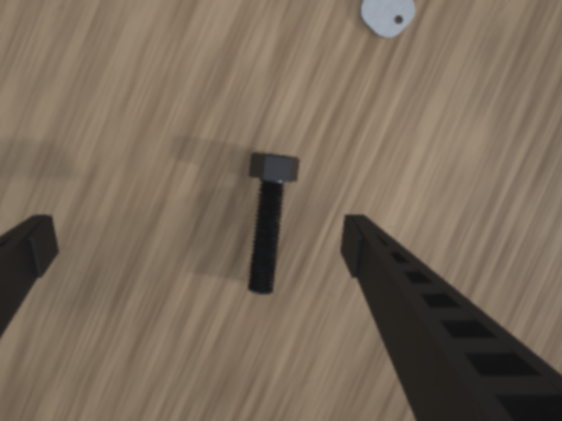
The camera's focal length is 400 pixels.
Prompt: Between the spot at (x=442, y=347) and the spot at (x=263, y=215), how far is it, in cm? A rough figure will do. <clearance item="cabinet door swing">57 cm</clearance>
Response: 10 cm

